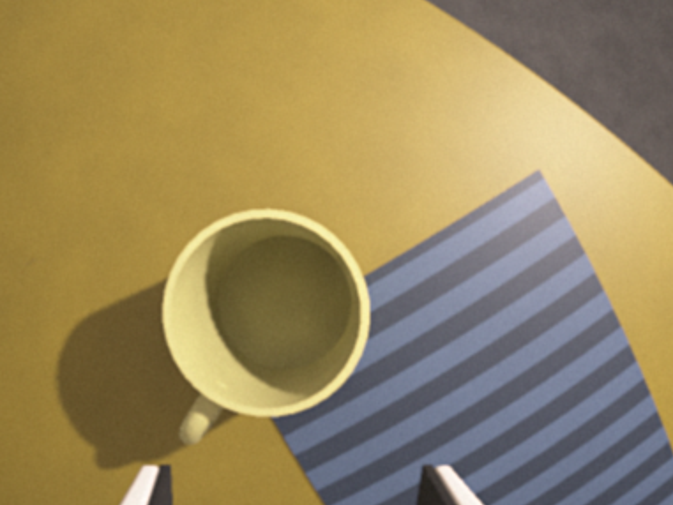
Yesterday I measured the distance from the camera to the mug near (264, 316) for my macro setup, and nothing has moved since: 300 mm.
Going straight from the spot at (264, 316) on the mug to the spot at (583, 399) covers 198 mm.
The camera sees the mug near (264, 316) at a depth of 300 mm.
